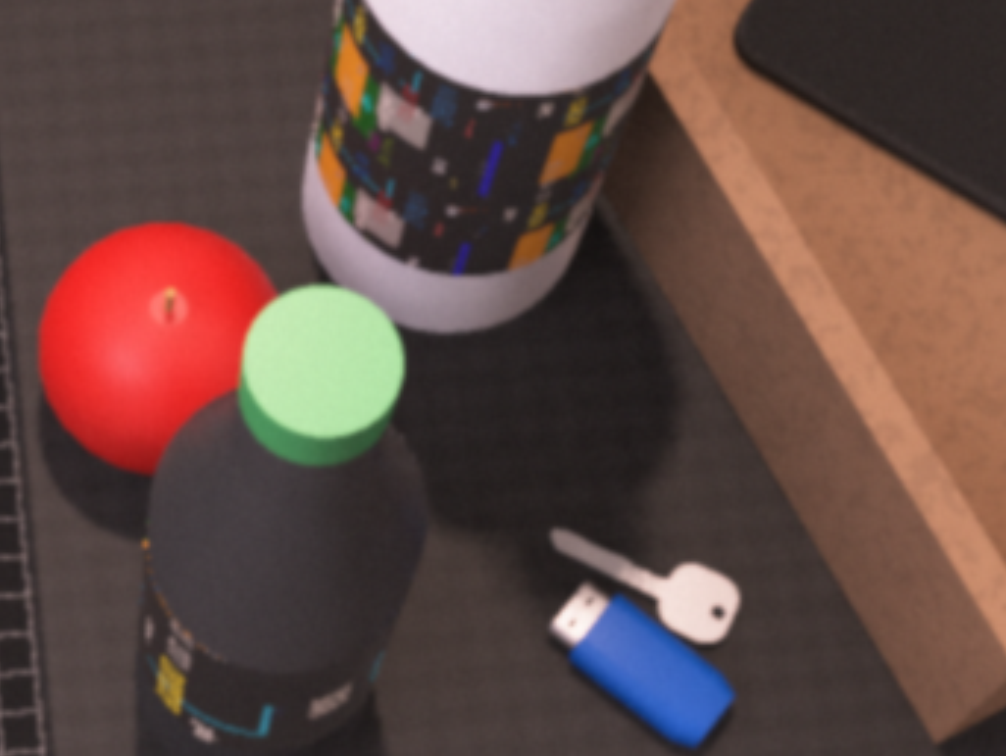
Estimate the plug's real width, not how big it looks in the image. Approximately 0.8 inches.
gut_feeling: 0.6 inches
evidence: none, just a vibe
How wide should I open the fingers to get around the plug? Close to 0.8 inches.
